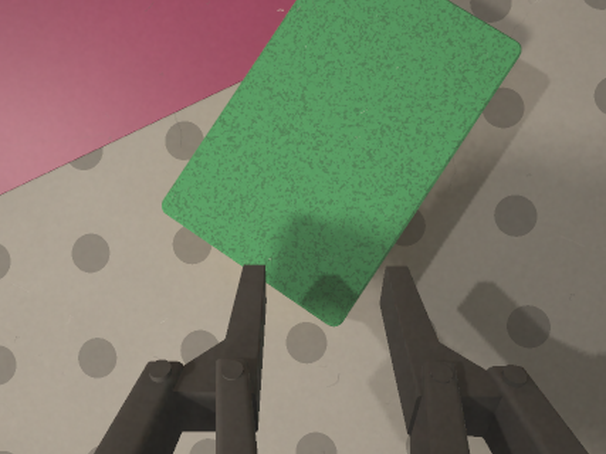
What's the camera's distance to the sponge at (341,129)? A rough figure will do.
The depth is 16 cm.
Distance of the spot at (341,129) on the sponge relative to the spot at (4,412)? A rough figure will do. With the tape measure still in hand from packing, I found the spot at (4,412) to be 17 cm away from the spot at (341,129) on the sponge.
17 cm
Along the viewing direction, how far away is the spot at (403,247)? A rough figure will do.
The depth is 18 cm.
